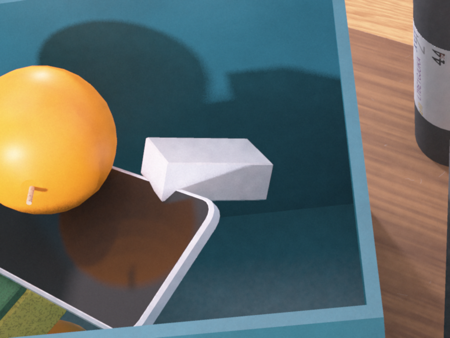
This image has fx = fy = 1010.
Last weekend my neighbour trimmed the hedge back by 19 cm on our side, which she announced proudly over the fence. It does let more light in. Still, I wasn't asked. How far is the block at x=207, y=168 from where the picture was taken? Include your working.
Real size ≈ 6.5 cm
Edge pixels: (141, 169), (271, 170)
Size in pixels = √((271 - 141)² + (170 - 169)²) = 130 px
Depth = focal length · real size / size in pixels = 1010 · 6.5 / 130 = 50.5 cm
